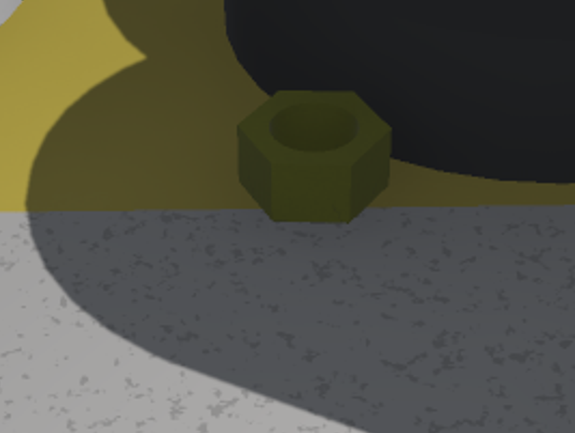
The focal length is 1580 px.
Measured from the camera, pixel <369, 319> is 21cm away.
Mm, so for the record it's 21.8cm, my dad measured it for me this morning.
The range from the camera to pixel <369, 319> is 21.8cm.
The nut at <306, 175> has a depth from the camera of 23.1cm.
